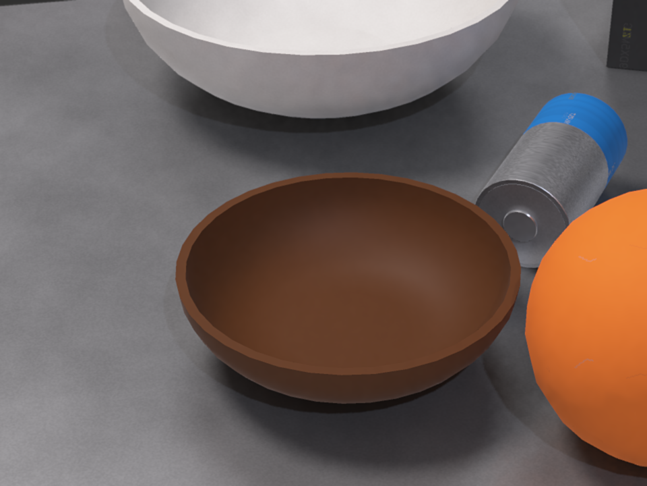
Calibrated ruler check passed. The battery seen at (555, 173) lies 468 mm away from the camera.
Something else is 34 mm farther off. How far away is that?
Going by the figure you gave, it's 502 mm.
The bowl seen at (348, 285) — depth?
It's 466 mm away.
